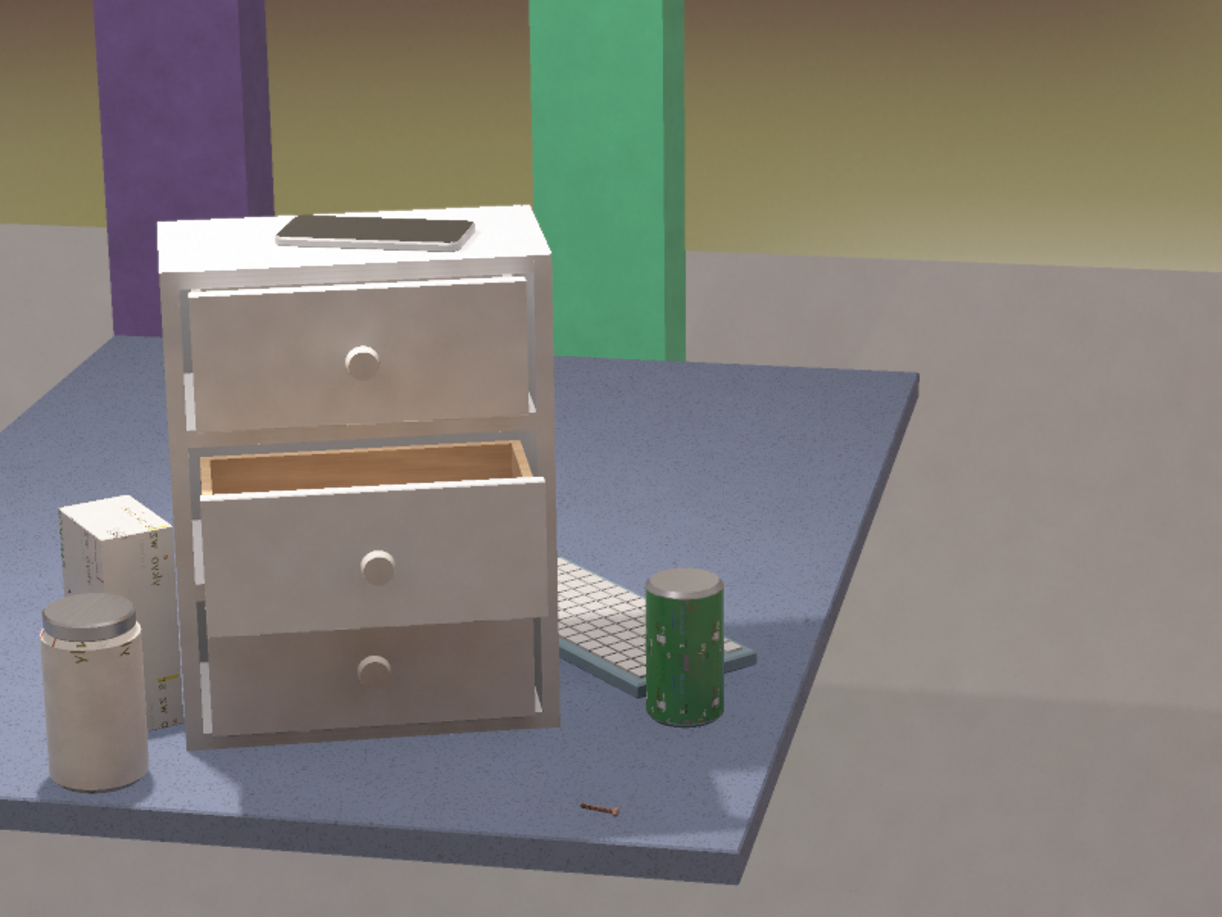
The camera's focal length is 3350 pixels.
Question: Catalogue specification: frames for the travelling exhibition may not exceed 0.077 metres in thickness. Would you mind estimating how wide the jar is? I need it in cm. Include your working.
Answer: Distance from the camera ≈ 269.4 cm
Opposite edges: (44, 696), (143, 690)
Apparent size = √((143 − 44)² + (696 − 690)²) = 99 px
Physical size = distance from the camera × apparent size ÷ focal length = 269.4 × 99 ÷ 3350 = 8.0 cm
